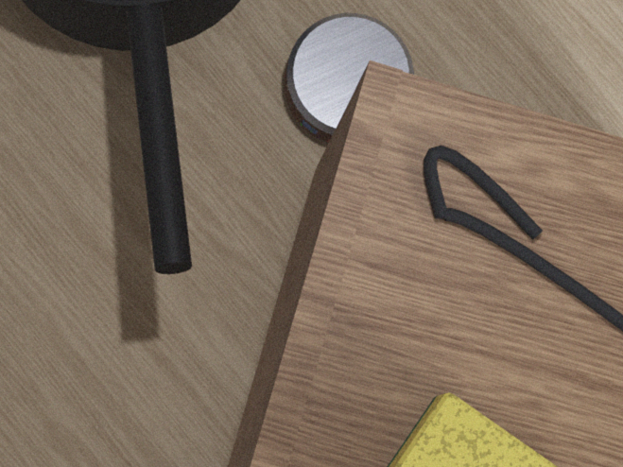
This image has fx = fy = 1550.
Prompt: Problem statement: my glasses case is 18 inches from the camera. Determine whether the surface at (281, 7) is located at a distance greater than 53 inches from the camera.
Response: No

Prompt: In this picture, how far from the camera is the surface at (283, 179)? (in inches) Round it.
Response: Approximately 42 inches

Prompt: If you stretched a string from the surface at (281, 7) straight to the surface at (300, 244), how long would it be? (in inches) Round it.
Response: Approximately 8 inches

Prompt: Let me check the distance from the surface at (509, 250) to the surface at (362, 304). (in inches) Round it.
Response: Approximately 3 inches

